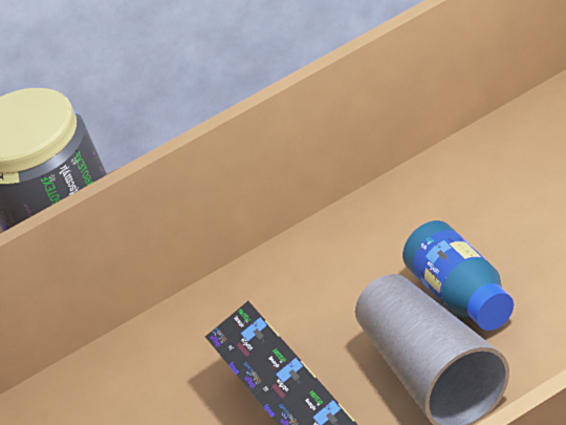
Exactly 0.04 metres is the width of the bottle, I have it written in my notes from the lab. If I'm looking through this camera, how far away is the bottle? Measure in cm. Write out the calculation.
True size = 4.0 cm, as given
Endpoints: (438, 298), (480, 255)
Size in pixels = sqrt((480 - 438)^2 + (298 - 255)^2) = 60 px
Focal length: about 2070 px
Distance = focal length * true size / size in pixels = 2070 * 4.0 / 60 = 138.0 cm
